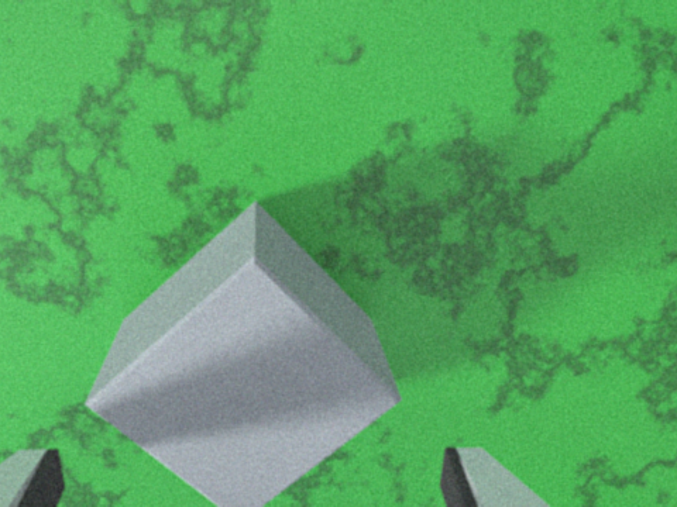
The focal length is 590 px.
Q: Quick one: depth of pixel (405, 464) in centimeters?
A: Close to 18.6 centimeters.
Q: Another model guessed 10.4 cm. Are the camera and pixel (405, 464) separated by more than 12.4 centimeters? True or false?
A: True.
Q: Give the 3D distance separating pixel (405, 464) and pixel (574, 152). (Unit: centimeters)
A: approx 10.5 centimeters
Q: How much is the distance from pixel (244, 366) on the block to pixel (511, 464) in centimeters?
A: ~11.1 centimeters
